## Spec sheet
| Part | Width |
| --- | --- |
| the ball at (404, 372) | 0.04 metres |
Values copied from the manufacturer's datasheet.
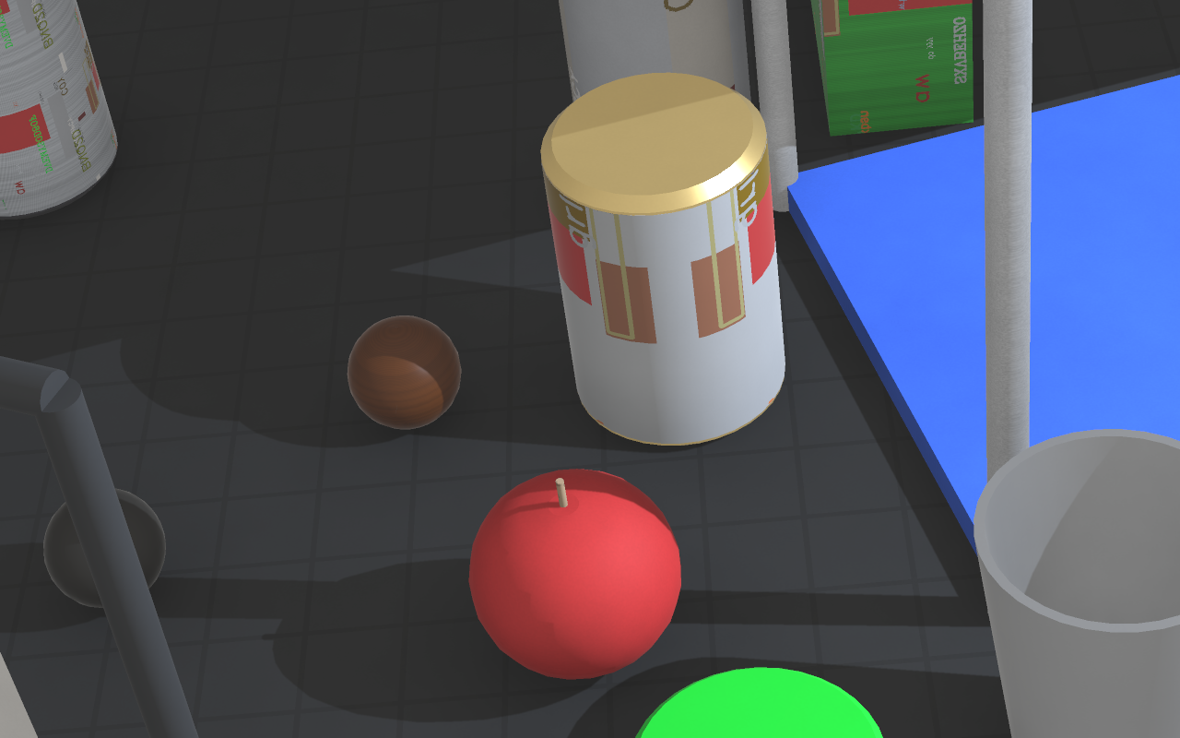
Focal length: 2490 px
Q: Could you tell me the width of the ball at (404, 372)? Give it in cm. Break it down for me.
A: Physical size: about 4.0 cm (your figure)
Answer: 4.0 cm
